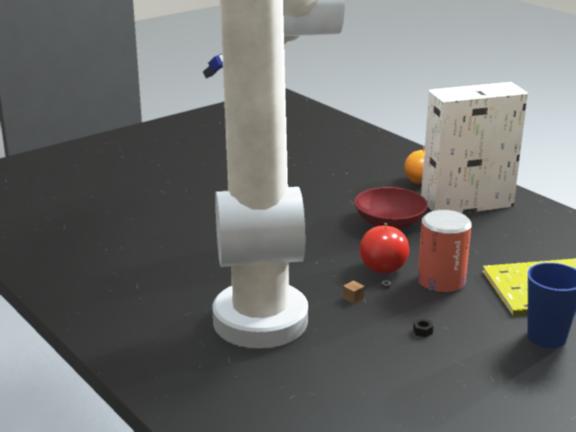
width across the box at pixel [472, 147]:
0.6ft
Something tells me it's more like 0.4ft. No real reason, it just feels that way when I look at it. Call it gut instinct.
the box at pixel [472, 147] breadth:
0.6ft
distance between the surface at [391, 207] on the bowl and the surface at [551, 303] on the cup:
1.6ft
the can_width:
0.2ft
